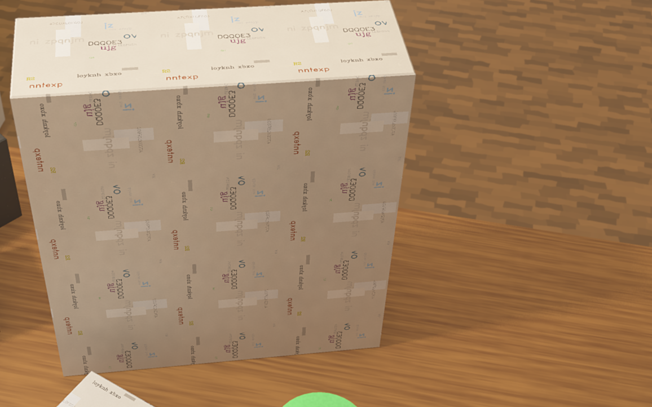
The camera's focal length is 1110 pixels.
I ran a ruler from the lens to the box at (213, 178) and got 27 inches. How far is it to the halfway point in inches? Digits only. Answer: 13.5
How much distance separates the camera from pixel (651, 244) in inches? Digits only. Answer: 99.6
